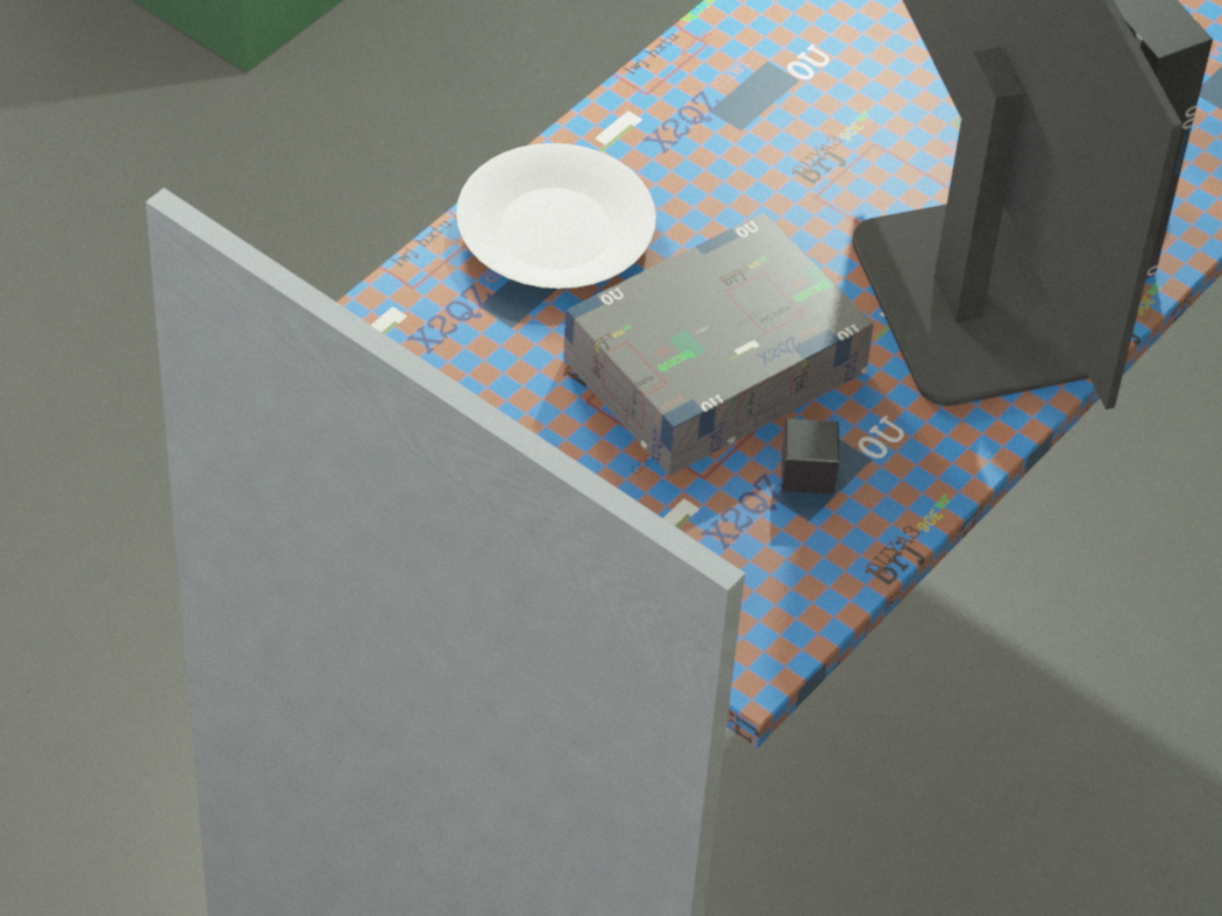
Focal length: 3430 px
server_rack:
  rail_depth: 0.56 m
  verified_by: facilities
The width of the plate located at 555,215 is 0.17 m.
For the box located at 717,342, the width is 0.22 m.
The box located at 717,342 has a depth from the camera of 2.86 m.
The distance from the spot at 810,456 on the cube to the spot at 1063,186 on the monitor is 0.3 m.
